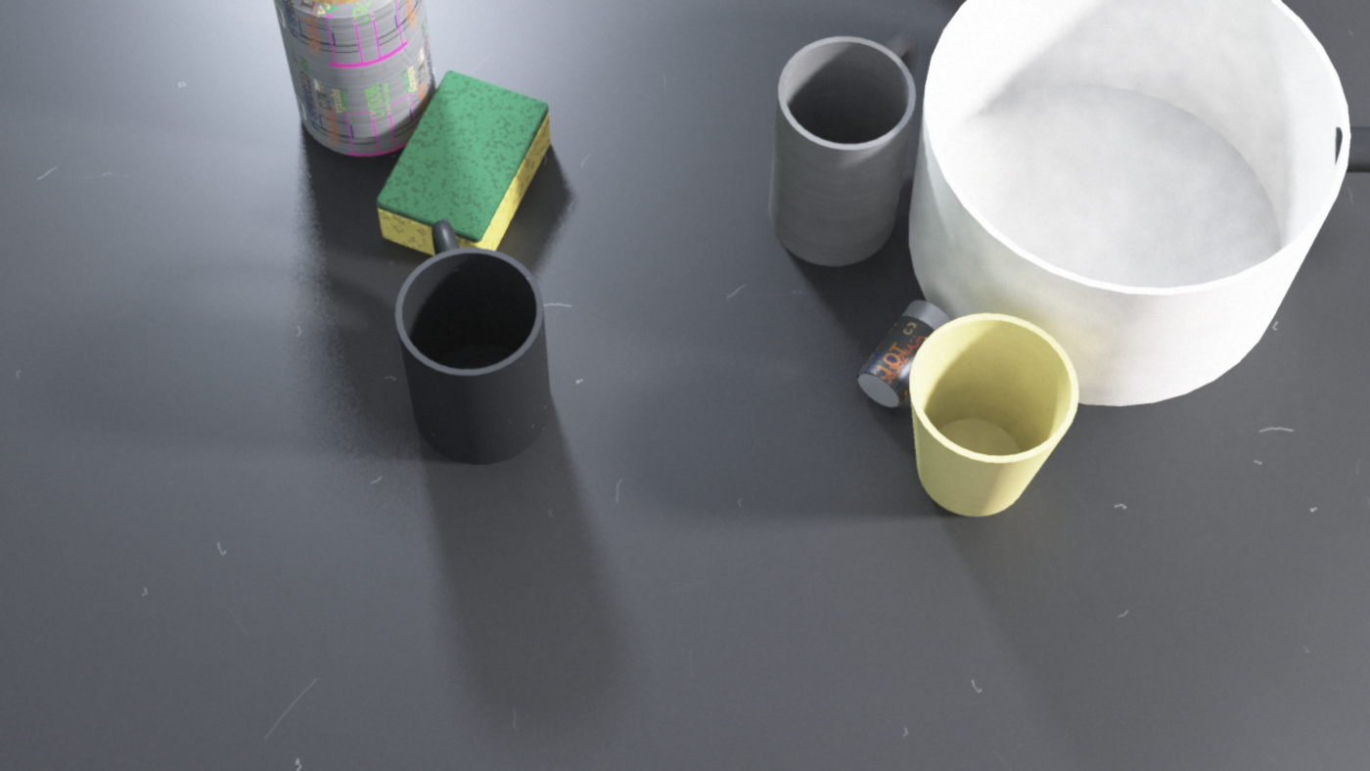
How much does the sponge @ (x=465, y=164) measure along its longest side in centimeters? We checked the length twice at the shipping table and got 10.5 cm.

10.5 cm.

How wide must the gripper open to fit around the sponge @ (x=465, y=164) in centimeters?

Approx. 7.1 cm.

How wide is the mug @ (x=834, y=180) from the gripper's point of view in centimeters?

Approx. 7 cm.

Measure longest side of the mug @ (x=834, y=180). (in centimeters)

Approx. 13.4 cm.

